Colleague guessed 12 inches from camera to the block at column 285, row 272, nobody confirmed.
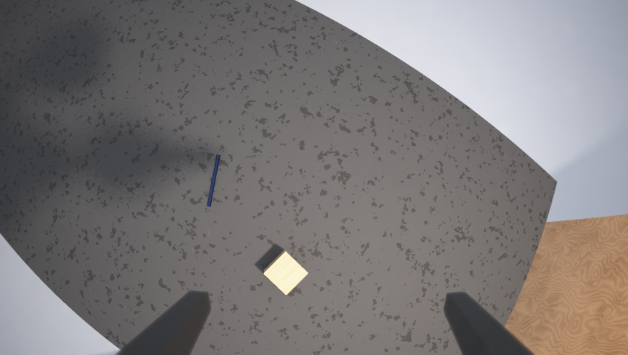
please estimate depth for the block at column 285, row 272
13.5 inches
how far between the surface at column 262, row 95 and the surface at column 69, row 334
44.5 inches
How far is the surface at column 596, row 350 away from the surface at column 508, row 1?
66.5 inches
